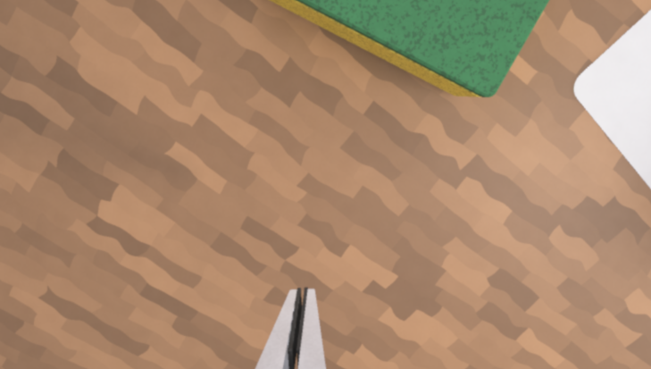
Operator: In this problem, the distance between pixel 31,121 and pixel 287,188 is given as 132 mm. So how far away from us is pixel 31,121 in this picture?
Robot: Along the camera's viewing axis, pixel 31,121 is 180 mm out.
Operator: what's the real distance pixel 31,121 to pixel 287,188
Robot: Straight-line distance, pixel 31,121 to pixel 287,188: 132 mm.
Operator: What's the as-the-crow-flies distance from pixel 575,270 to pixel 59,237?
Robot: From pixel 575,270 to pixel 59,237 it is 291 mm.
